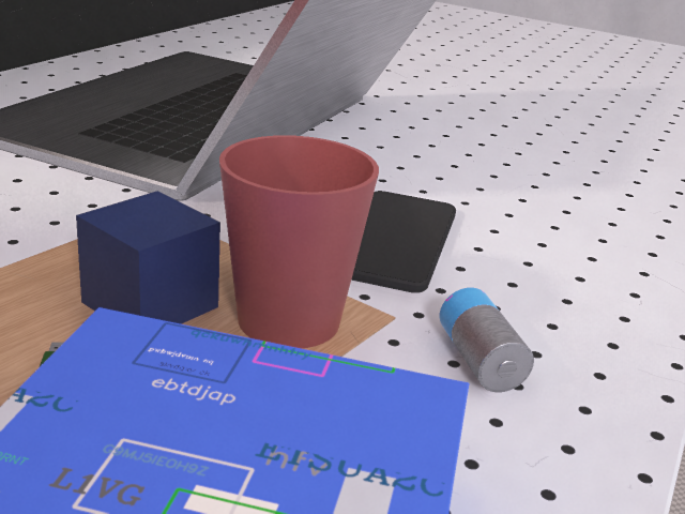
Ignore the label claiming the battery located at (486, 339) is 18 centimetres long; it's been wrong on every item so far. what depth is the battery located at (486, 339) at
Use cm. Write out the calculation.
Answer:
Physical size ~ 6.7 cm
Edges: (450, 296), (520, 384)
Size in pixels = sqrt((520 - 450)**2 + (384 - 296)**2) = 112 px
Focal length ~ 830 px
Distance = focal length * physical size / size in pixels = 830 * 6.7 / 112 = 49.7 cm
